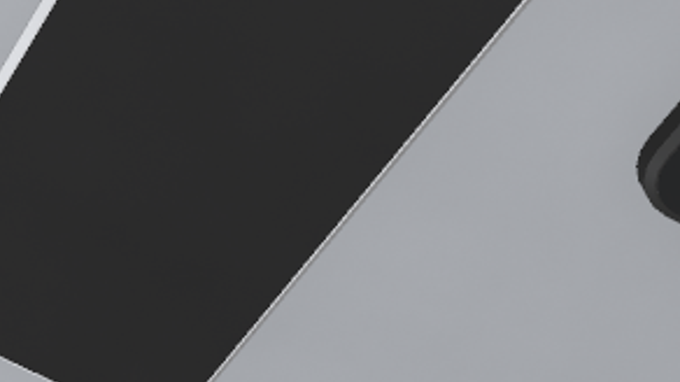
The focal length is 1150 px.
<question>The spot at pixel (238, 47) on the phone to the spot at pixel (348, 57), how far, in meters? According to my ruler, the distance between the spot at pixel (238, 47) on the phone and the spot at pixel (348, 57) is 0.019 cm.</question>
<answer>About 0.019 m, going by the photo. Is 0.019 cm a typo?</answer>
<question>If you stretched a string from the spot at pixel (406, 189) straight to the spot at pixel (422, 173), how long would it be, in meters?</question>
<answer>approx. 0.005 m</answer>
